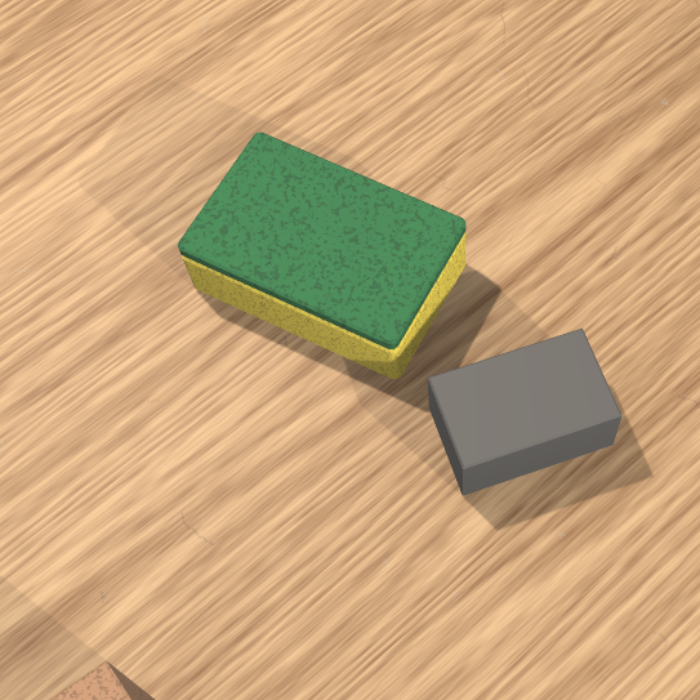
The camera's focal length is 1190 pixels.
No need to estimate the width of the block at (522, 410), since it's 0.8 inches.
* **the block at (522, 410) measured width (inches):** 0.8
